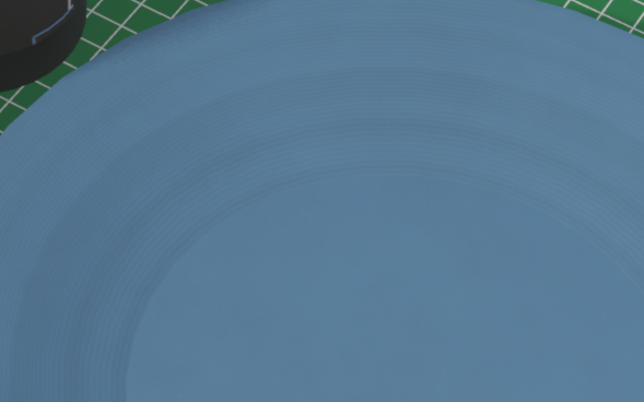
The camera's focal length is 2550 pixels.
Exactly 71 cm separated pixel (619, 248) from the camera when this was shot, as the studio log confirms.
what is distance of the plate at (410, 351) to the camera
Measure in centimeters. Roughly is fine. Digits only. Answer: 69
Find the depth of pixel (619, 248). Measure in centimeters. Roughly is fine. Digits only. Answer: 71
